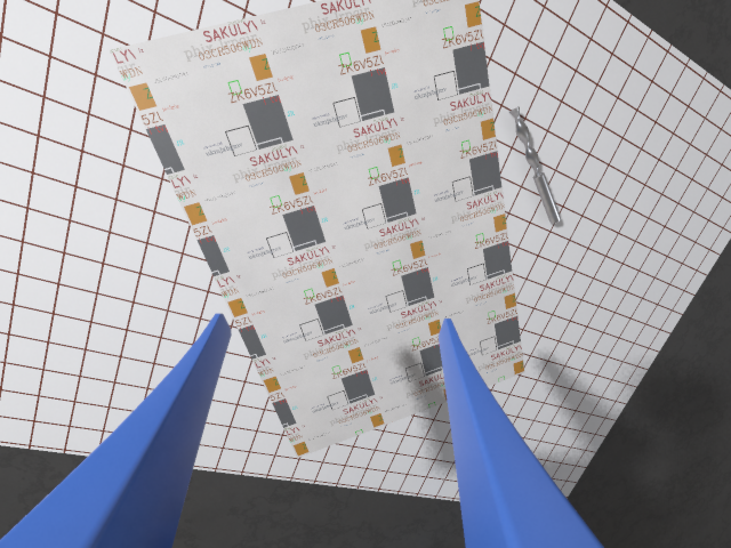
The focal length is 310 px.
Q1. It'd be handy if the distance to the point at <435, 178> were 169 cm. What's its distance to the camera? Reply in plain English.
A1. Estimated at 21.7 cm.

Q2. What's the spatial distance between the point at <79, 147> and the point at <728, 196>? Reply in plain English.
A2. Close to 47.8 cm.

